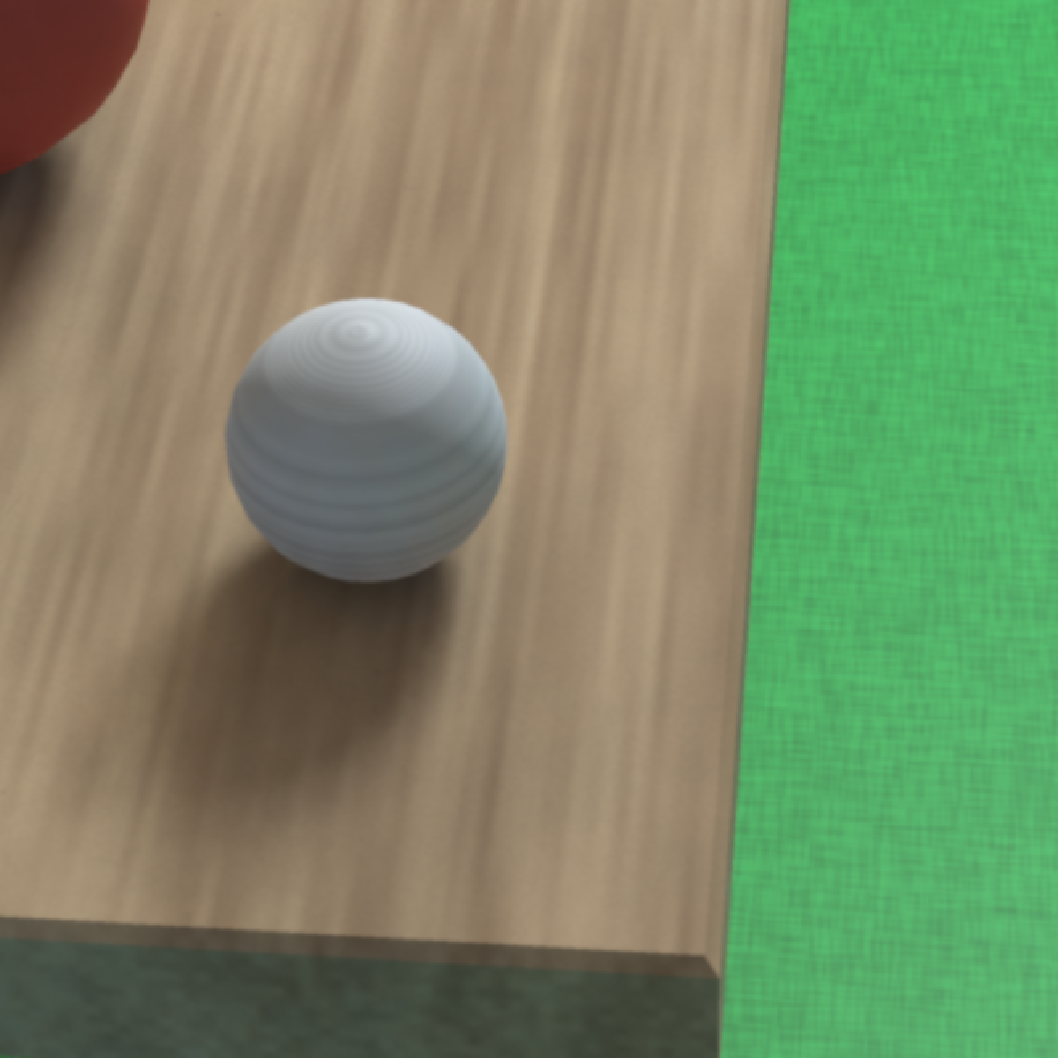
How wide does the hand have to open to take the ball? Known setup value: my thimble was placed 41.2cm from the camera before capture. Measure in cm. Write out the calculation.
Distance ≈ 48.0 cm
Opposite edges: (225, 440), (507, 440)
Size in pixels = 507 - 225 = 282 px
Focal length ≈ 3460 px
Physical size = distance * size in pixels / focal length = 48.0 * 282 / 3460 = 3.9 cm
